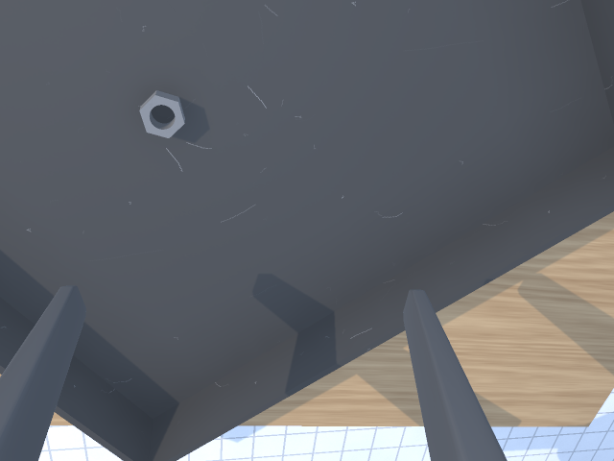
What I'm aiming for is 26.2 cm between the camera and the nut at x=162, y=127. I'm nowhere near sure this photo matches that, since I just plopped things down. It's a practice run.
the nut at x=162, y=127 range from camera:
16.6 cm
